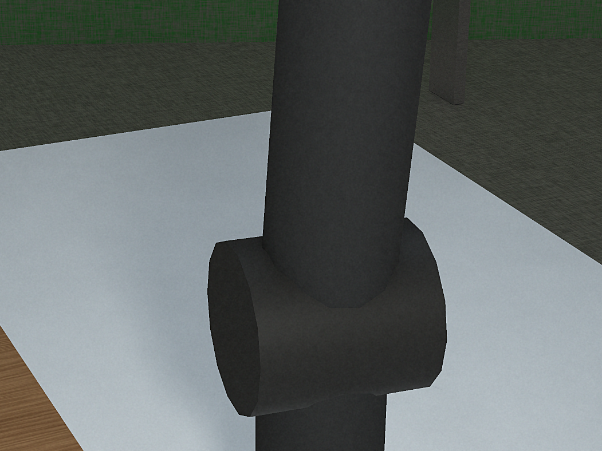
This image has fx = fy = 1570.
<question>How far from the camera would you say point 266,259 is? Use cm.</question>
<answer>Its depth is about 55 centimeters.</answer>
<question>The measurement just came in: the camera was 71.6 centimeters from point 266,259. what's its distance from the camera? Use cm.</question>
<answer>71.6 centimeters.</answer>
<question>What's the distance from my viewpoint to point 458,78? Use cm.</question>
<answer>That's 505.4 centimeters.</answer>
